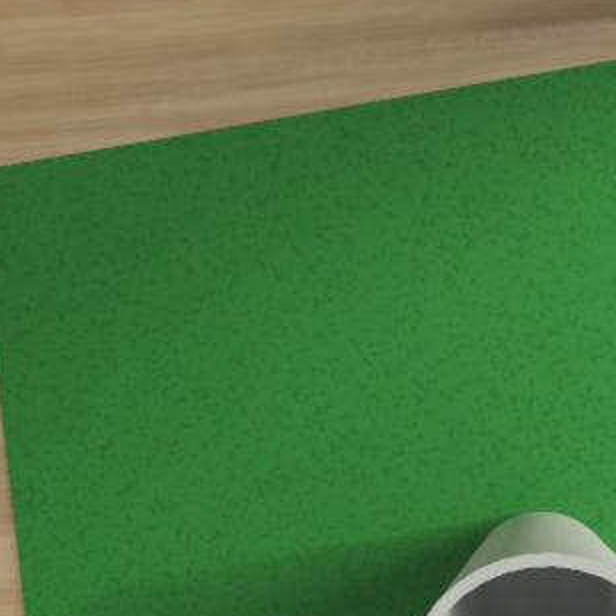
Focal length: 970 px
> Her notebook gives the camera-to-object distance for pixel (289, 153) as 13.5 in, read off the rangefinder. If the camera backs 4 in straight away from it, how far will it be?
Going by the figure you gave, it's 17.5 in.
